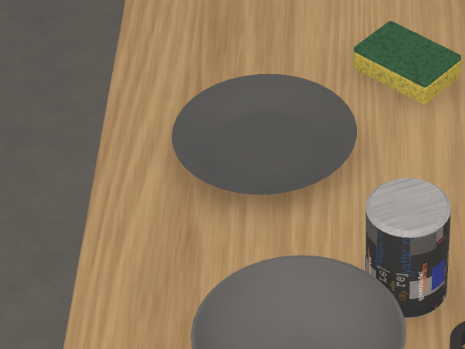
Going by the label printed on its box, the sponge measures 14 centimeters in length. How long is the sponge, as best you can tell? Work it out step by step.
Actual span = 14.0 cm (as stated)
No estimate is needed, so the answer is 14.0 cm.
